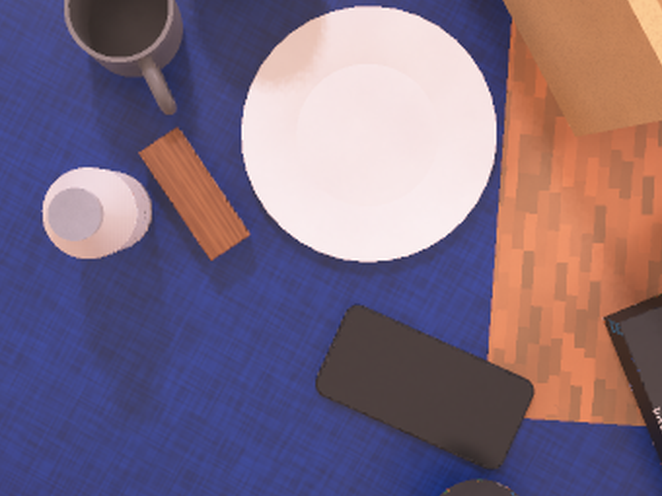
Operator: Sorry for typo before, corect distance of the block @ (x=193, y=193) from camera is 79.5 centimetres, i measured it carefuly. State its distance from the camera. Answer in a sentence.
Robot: No need to estimate: it's 79.5 centimetres.
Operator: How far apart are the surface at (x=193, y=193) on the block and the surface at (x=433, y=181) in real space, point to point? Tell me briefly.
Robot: 17 centimetres
